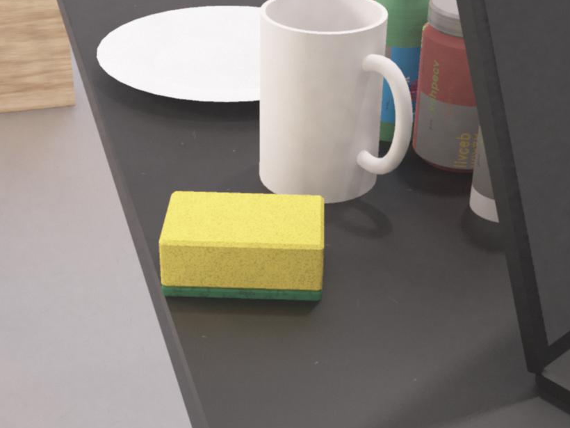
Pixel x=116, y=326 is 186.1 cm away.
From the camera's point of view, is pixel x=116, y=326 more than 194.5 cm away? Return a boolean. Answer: False
